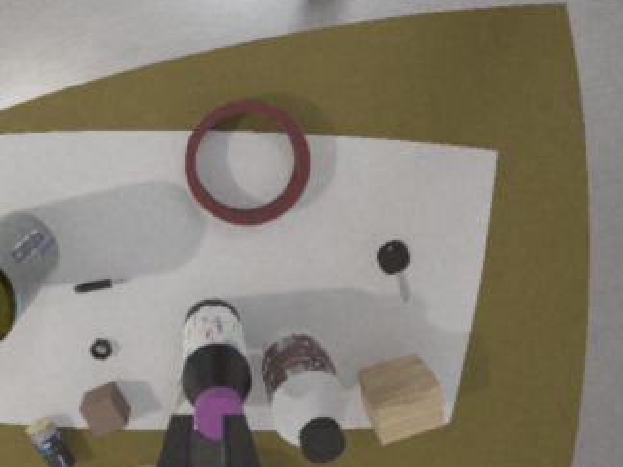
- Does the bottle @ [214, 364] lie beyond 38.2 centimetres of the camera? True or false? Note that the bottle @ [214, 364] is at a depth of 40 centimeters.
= true
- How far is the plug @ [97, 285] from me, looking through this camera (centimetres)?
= 48.7
